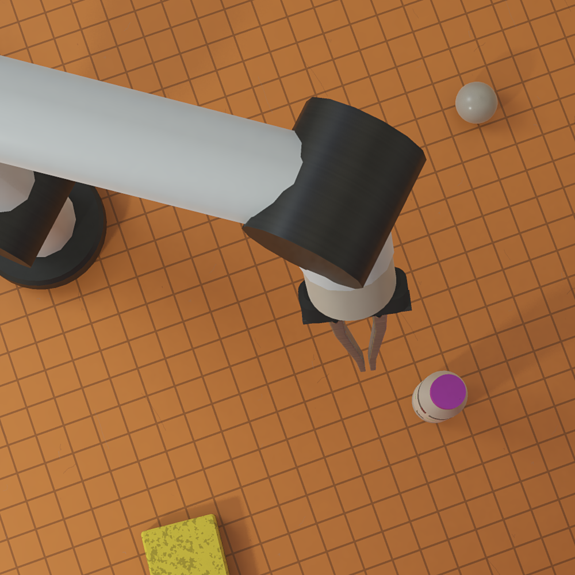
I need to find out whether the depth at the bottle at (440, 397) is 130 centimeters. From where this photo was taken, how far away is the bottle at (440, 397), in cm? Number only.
134.7
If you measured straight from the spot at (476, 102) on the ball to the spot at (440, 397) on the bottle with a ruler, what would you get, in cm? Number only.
29.9
